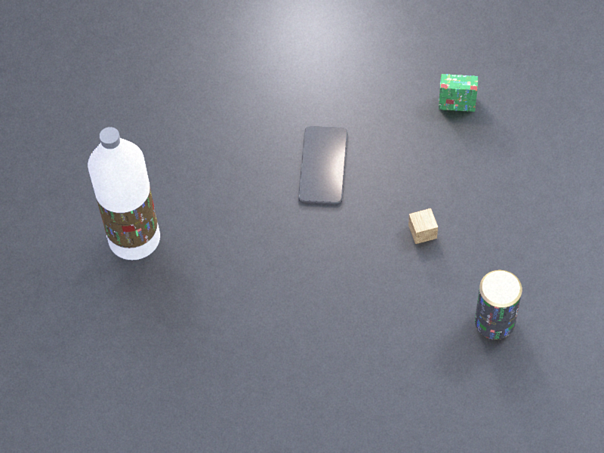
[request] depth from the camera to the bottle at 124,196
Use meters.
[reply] About 2.43 m
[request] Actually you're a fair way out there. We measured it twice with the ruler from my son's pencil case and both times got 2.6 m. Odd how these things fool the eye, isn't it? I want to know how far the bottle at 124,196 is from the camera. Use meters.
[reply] 2.6 m
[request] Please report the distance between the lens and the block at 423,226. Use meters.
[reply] About 2.76 m
